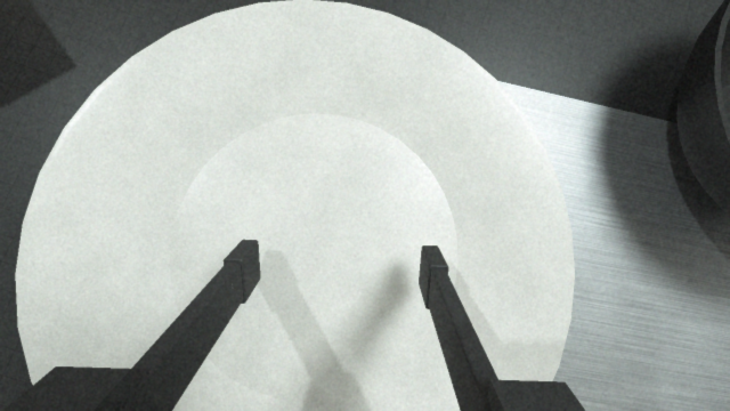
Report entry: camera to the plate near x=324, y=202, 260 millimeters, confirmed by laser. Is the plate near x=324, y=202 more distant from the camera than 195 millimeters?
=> Yes
